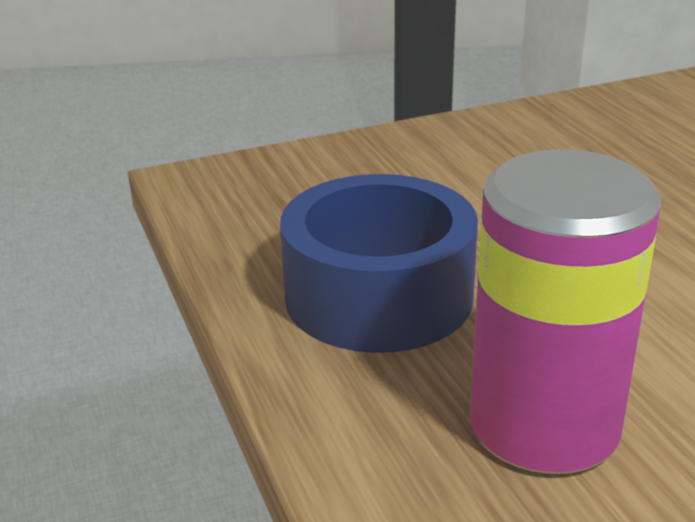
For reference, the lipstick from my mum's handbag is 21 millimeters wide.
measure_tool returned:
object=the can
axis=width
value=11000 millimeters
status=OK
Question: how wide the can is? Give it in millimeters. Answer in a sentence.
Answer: 11000 millimeters can't be right. It looks like about 64 millimeters.

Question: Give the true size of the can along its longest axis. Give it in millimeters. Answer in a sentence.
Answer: It's about 133 millimeters long.

